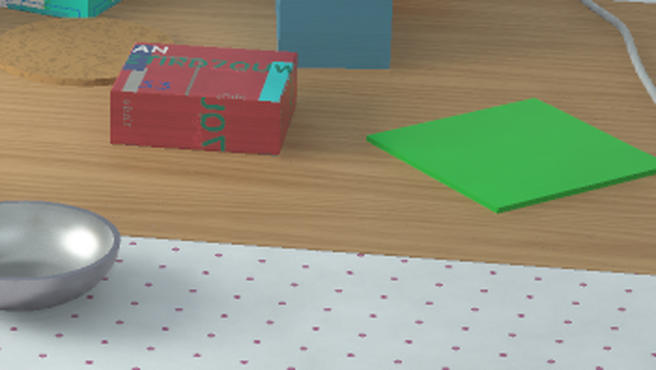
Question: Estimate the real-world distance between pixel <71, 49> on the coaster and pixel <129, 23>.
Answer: ~52 millimetres

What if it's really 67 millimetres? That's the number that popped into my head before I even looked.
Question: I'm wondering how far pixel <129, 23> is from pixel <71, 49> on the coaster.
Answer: ~52 millimetres

